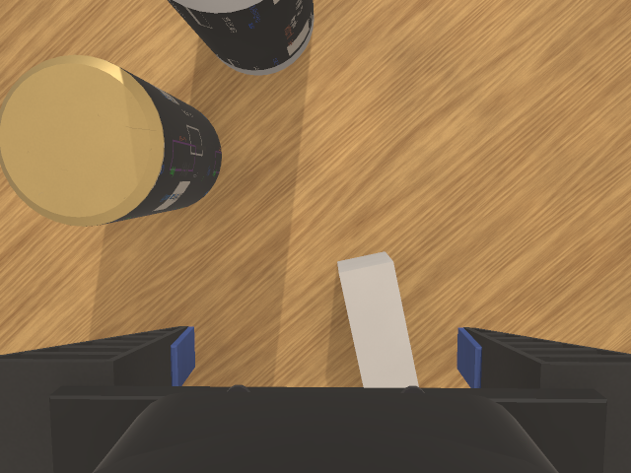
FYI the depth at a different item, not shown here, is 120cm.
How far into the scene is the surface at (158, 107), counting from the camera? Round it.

20cm

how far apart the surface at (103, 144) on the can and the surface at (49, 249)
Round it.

16cm

